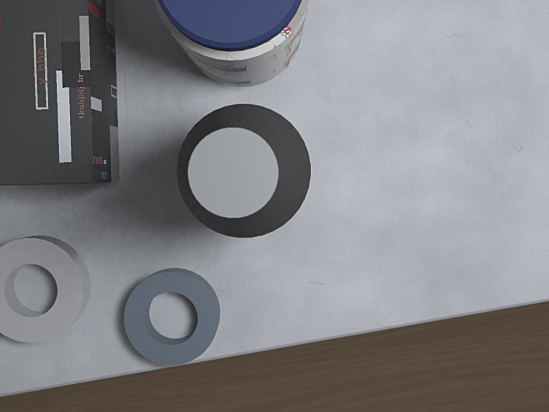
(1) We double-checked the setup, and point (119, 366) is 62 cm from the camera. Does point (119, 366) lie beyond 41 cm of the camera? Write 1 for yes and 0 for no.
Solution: 1
